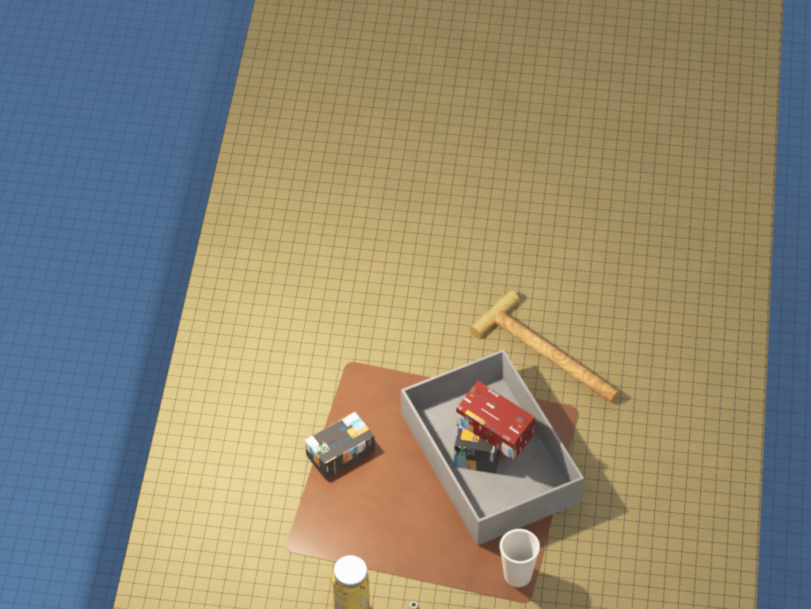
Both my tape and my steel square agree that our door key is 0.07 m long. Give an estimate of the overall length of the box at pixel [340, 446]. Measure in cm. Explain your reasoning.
Distance ≈ 407.4 cm
Edge pixels: (311, 461), (369, 429)
Span in pixels = √((369 − 311)² + (461 − 429)²) = 66 px
Focal length ≈ 2360 px
True span = distance × span in pixels ÷ focal length = 407.4 × 66 ÷ 2360 = 11.4 cm
